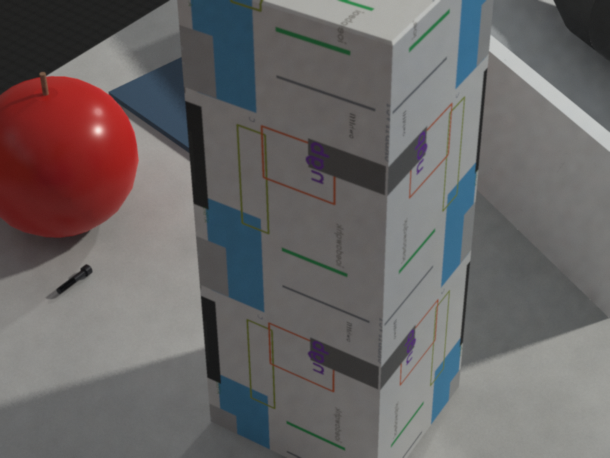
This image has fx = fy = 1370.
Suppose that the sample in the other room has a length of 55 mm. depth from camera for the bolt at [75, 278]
Approximately 581 mm
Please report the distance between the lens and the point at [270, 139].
Approximately 416 mm
